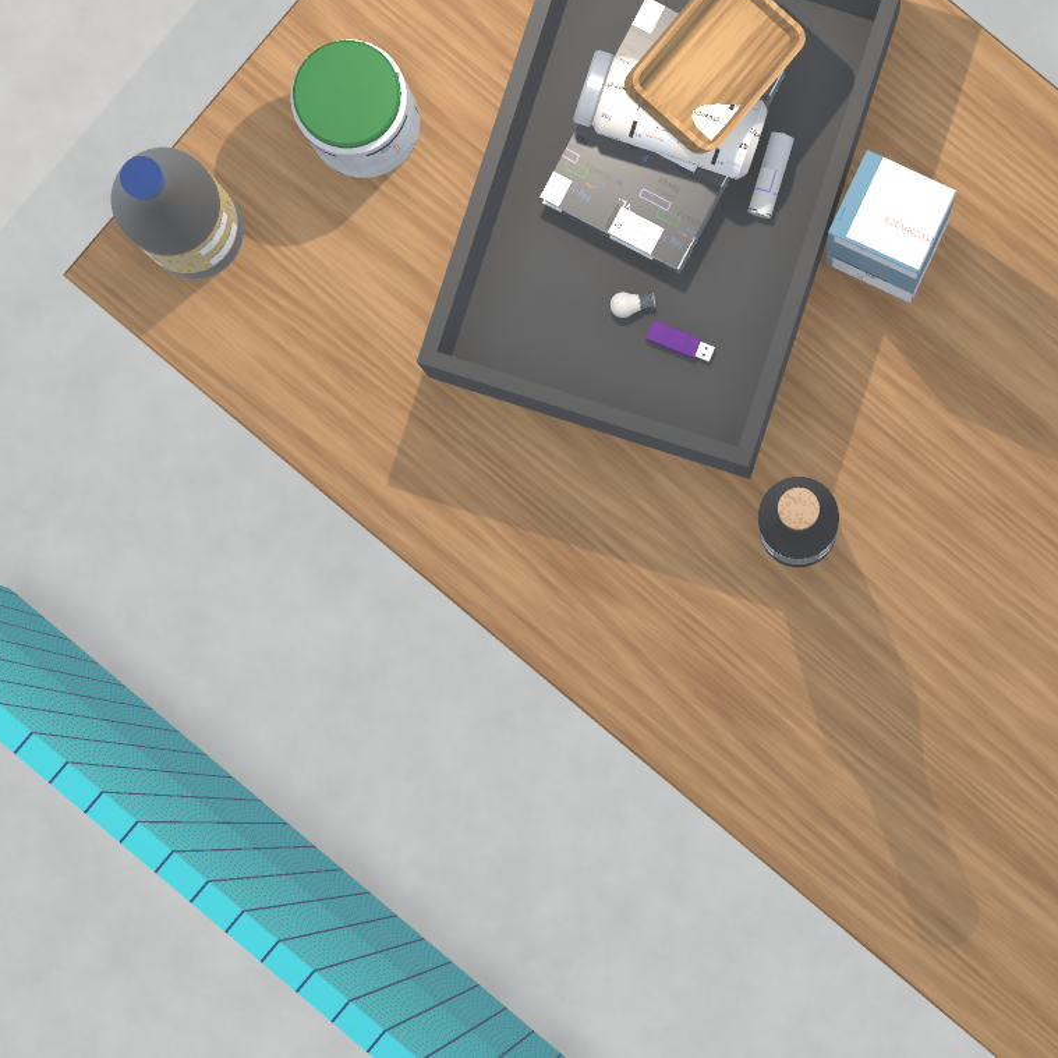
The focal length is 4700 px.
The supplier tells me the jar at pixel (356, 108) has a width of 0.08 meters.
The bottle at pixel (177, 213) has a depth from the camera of 3.22 meters.
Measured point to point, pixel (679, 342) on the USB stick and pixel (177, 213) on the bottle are 0.4 meters apart.
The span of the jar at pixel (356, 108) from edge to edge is 0.08 meters.
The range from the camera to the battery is 3.41 meters.
